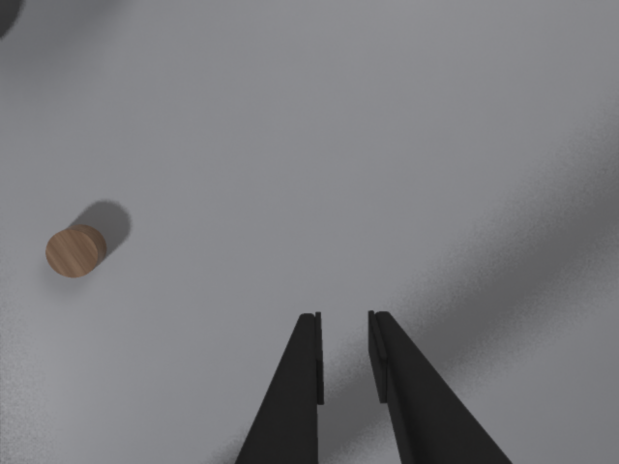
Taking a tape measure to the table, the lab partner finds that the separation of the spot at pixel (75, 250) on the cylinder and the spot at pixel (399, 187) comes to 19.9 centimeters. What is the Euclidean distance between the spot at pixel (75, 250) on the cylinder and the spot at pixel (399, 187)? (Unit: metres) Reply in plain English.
The 3D distance between the spot at pixel (75, 250) on the cylinder and the spot at pixel (399, 187) comes to 0.199 m.
